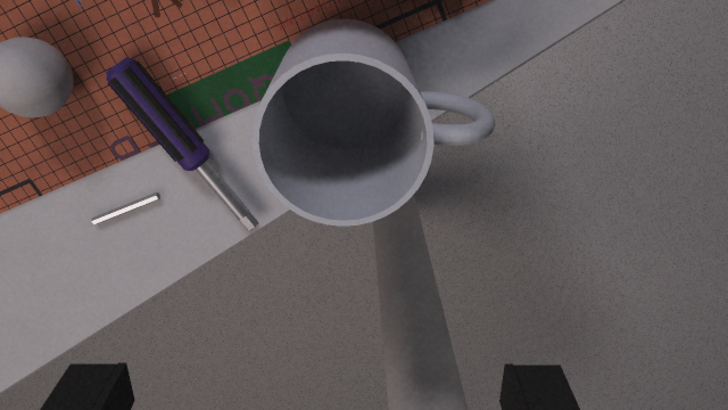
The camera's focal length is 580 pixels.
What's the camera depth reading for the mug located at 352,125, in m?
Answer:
0.351 m
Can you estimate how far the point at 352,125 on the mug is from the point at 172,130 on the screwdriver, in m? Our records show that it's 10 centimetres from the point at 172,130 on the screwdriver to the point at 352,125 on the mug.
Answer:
0.1 m
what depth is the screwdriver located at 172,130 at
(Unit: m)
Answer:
0.318 m
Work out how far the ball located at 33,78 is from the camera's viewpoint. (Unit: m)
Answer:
0.285 m
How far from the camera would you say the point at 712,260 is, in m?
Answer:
1.252 m
